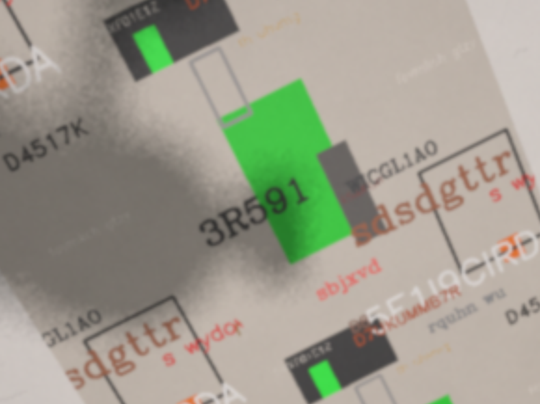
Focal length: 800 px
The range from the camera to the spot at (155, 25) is 31 centimetres.
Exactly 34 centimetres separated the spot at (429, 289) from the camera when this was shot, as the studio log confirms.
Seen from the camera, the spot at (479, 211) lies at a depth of 34 centimetres.
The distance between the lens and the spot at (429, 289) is 34 centimetres.
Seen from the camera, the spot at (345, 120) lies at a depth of 32 centimetres.
